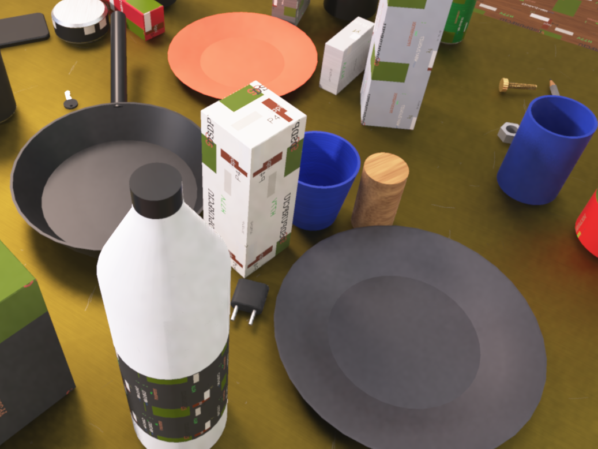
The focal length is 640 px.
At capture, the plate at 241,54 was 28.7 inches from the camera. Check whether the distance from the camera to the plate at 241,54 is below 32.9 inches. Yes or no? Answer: Yes
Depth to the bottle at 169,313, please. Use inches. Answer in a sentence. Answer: It's 11.8 inches away.
